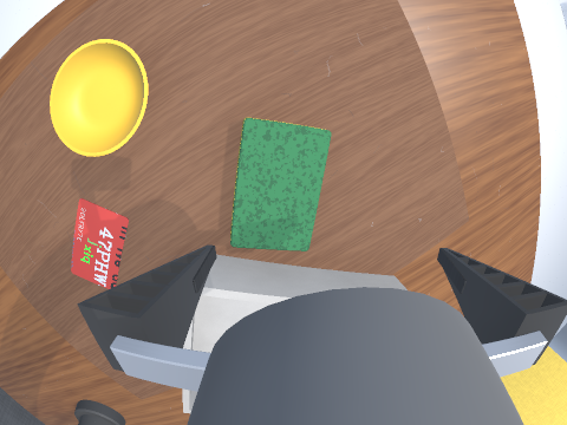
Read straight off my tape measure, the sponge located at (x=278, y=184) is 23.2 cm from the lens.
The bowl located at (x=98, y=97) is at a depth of 20.2 cm.
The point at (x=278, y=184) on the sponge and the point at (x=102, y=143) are 16.1 cm apart.
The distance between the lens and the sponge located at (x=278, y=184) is 23.2 cm.
